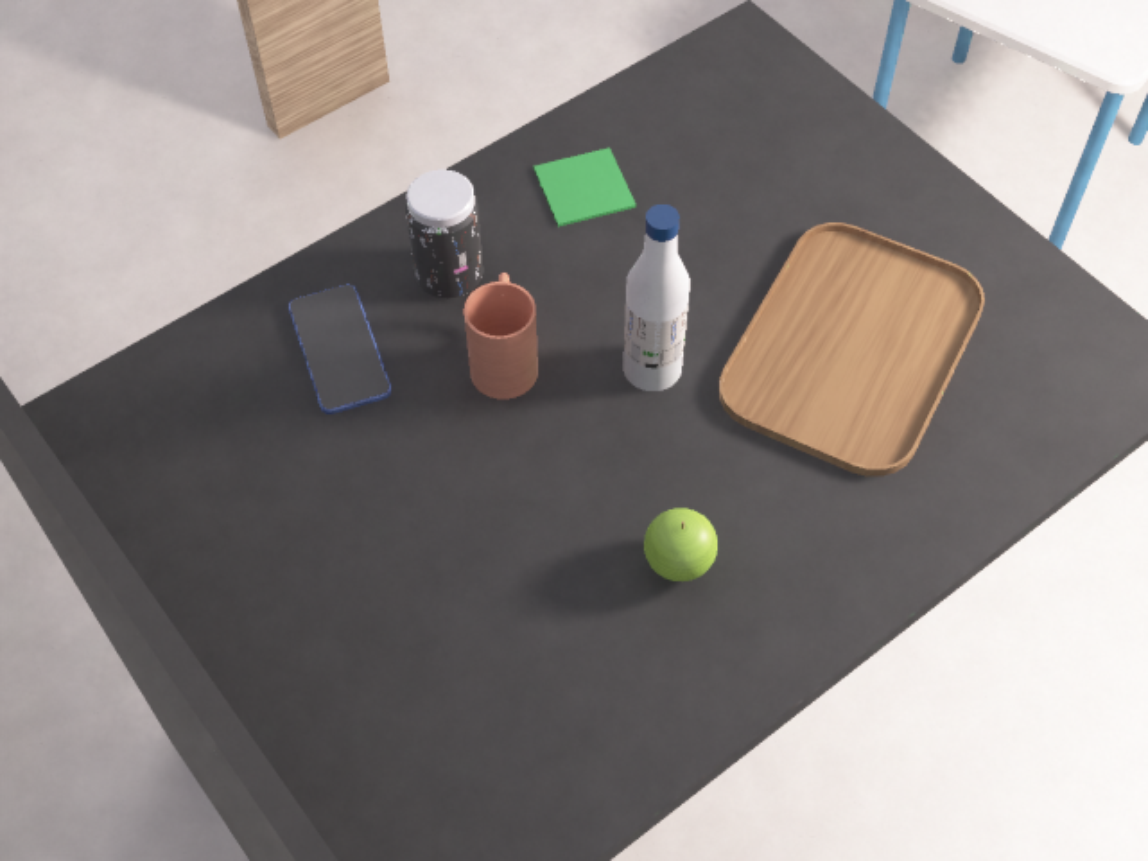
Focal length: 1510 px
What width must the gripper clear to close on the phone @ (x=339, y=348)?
approx. 0.07 metres
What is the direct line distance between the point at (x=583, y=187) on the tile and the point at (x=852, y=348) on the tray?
approx. 0.35 metres
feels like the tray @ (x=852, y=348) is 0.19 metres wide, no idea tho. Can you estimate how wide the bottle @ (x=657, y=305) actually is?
approx. 0.06 metres
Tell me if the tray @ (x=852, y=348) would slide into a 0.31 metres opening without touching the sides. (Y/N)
Y
